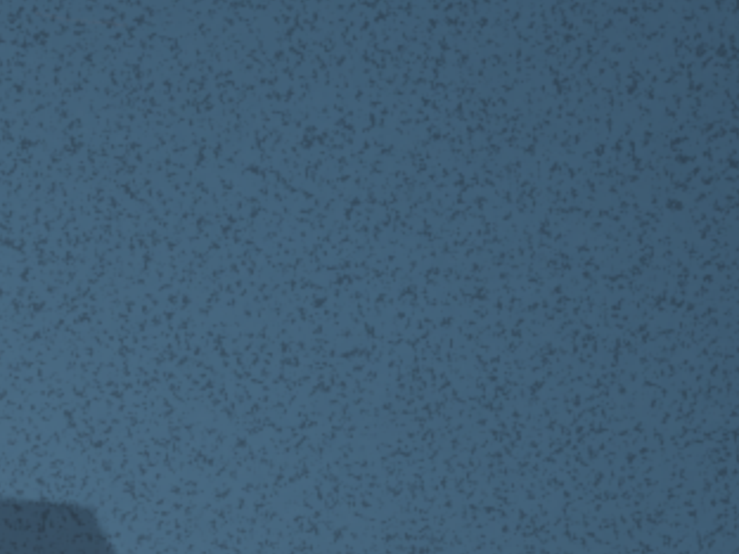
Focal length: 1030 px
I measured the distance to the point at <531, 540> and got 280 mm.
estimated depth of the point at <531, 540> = 280 mm.
